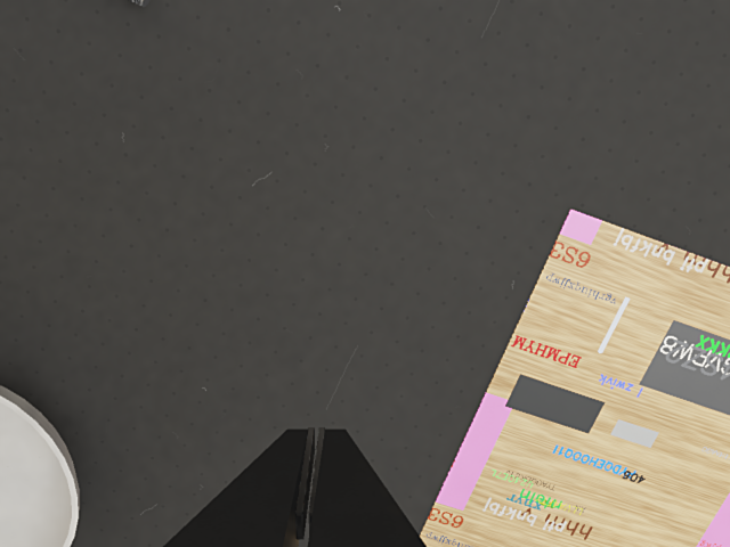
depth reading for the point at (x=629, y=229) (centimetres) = 31.3
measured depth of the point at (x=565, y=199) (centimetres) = 30.9
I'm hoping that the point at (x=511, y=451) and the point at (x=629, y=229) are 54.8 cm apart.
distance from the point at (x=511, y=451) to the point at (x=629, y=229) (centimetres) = 13
